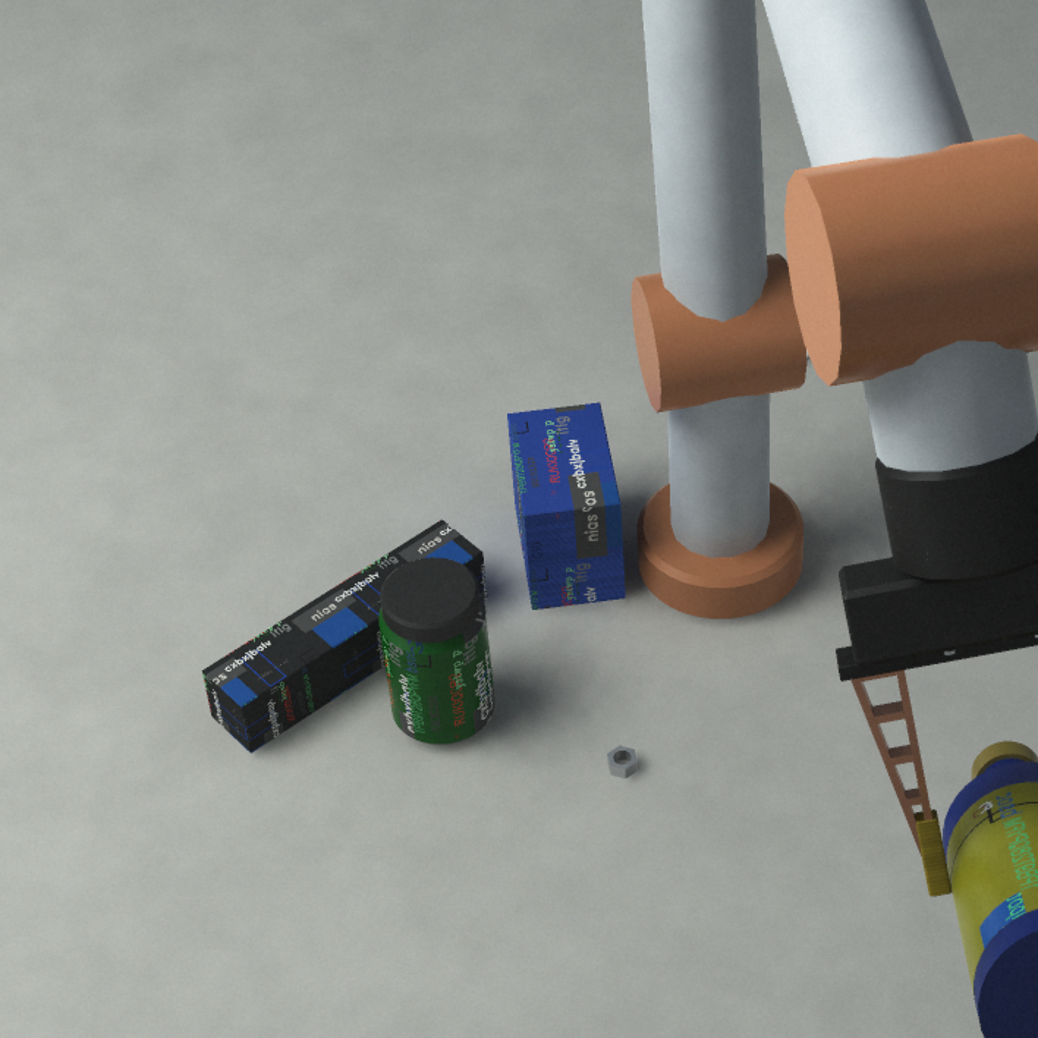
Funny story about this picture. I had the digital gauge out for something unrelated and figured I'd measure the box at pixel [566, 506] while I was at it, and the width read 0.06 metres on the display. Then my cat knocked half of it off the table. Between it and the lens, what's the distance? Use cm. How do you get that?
Actual span = 6.0 cm (from the question)
Endpoints: (517, 512), (619, 499)
Span in the image = √((619 − 517)² + (512 − 499)²) = 103 px
Focal length ≈ 2670 px
Depth = focal length × actual span / span in the image = 2670 × 6.0 / 103 = 155.5 cm
